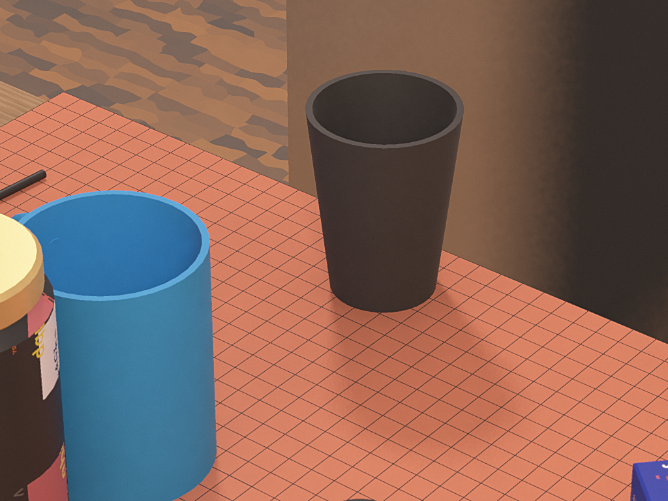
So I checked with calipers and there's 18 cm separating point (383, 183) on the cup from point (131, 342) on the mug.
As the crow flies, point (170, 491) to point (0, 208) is 26 cm.
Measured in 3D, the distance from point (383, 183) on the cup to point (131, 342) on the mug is 18 cm.
